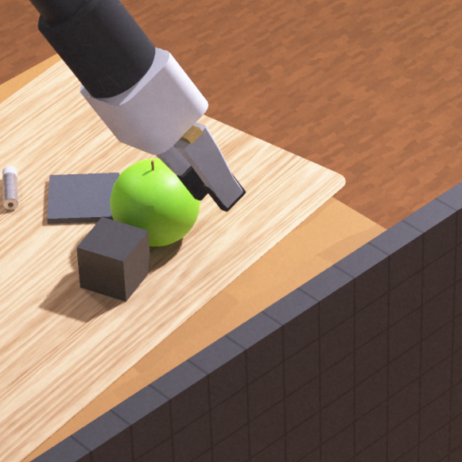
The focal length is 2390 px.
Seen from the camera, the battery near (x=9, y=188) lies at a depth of 2.23 m.
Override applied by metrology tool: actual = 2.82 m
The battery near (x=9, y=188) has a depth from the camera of 2.82 m.
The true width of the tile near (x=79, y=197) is 0.07 m.
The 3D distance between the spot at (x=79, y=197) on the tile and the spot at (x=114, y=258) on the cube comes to 0.19 m.
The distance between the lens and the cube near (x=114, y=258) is 2.63 m.
